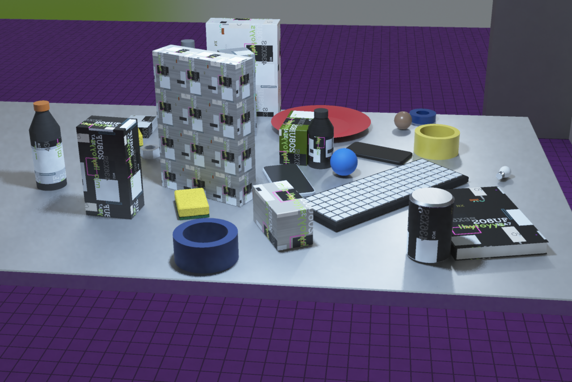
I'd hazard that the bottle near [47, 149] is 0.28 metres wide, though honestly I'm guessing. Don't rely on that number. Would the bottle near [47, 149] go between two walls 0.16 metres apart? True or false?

True

